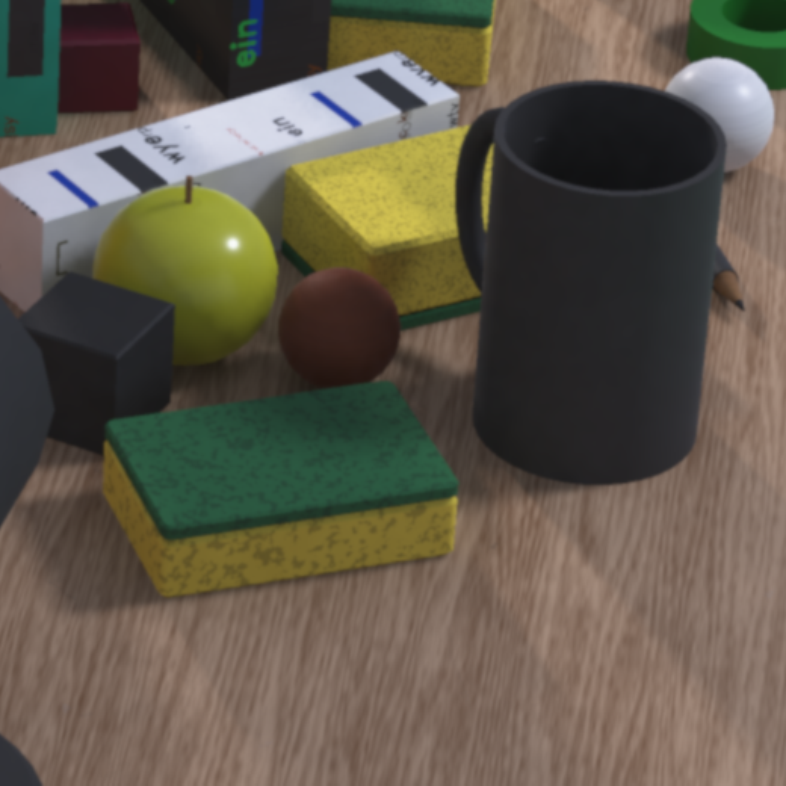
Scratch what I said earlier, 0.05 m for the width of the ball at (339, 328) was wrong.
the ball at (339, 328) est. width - 0.04 m
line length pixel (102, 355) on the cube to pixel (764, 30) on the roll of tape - 0.41 m
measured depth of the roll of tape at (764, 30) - 2.1 m
